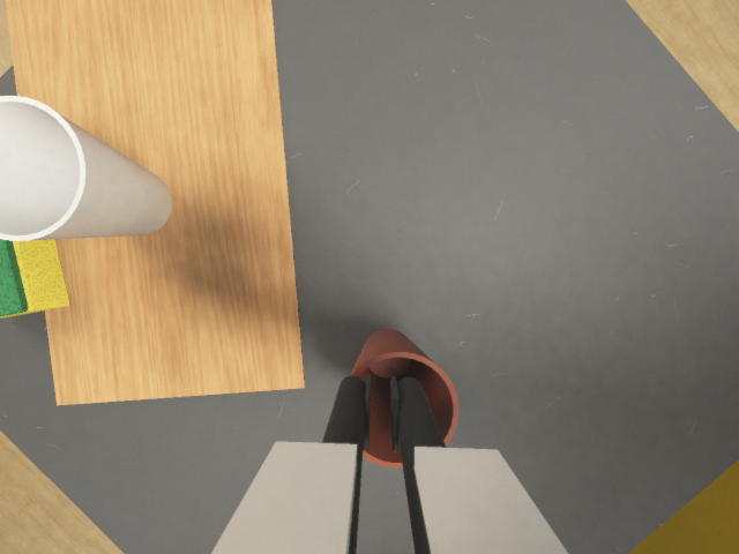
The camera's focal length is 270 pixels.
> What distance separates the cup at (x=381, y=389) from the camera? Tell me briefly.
Close to 22 centimetres.
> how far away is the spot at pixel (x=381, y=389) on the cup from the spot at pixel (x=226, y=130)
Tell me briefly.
About 25 centimetres, straight-line.
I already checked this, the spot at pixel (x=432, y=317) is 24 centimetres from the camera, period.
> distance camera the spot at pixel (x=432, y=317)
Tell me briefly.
Using the given value, 24 centimetres.
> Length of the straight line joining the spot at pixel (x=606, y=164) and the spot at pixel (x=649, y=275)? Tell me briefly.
Straight line: 10 centimetres.
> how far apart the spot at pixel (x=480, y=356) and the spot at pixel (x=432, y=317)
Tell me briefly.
Straight line: 6 centimetres.
